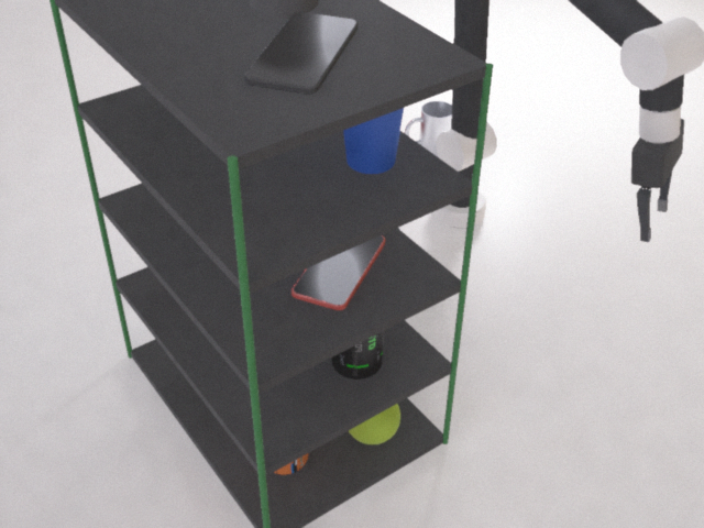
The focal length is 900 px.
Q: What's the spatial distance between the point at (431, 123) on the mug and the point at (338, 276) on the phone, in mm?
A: 797 millimetres
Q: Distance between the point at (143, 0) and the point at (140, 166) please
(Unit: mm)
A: 187 millimetres
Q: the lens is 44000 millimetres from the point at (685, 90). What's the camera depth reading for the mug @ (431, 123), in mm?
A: 1813 millimetres
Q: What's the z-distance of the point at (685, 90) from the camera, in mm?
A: That 44000 millimetres doesn't fit this picture. I'd estimate 2081 millimetres.
